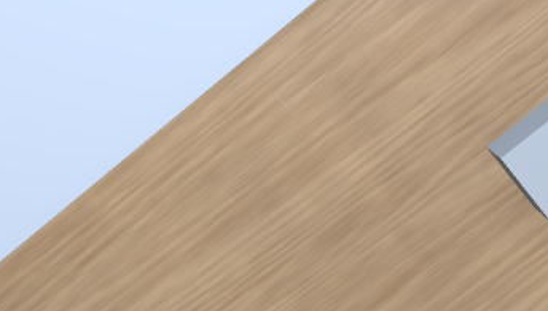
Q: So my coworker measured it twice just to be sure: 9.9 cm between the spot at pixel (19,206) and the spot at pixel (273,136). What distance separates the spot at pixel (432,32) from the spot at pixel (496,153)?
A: 4.9 cm
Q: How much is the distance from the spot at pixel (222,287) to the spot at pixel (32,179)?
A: 8.1 cm
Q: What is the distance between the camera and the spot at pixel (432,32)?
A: 29.9 cm
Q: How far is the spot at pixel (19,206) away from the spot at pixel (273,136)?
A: 9.9 cm
